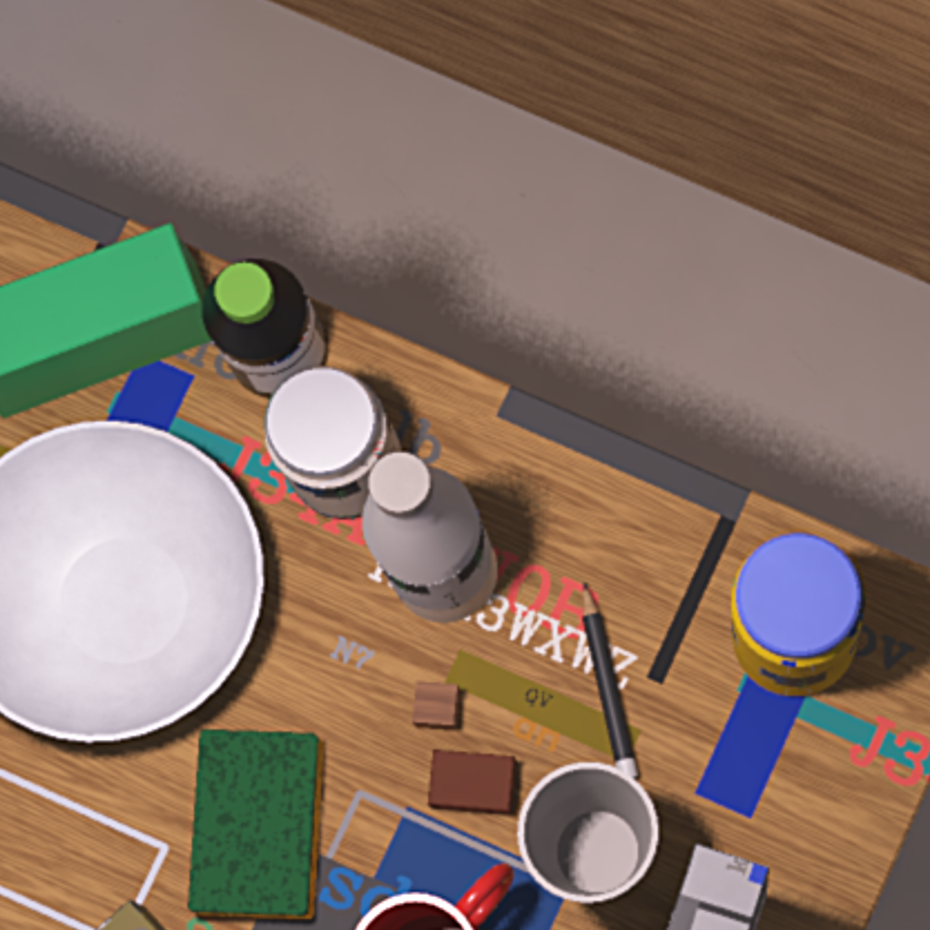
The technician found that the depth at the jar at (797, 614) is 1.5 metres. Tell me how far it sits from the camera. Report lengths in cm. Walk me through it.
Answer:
Distance ~ 150.0 cm (your figure)
There's nothing to calculate: the depth is 150.0 cm.
